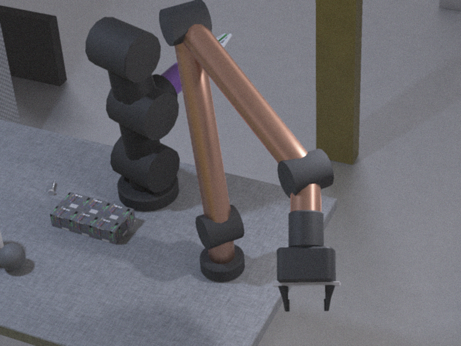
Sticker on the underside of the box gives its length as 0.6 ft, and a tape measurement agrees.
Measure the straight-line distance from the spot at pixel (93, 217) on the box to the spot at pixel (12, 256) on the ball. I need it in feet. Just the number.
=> 0.7
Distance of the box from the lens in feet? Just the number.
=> 8.3
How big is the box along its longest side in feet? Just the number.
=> 0.6
